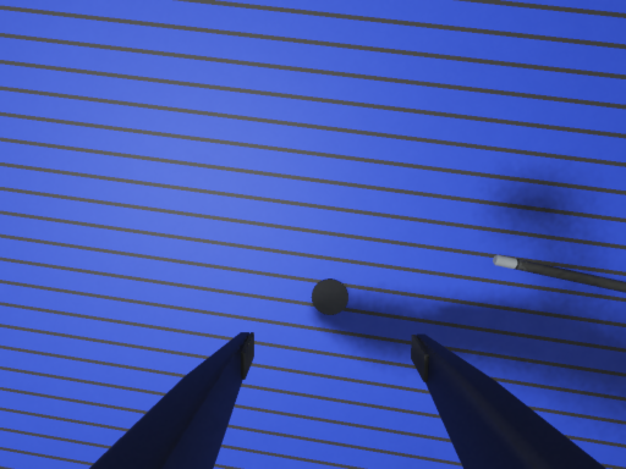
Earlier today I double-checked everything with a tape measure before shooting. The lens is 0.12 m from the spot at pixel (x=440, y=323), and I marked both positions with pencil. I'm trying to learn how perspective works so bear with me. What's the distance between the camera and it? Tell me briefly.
That's 0.12 m.
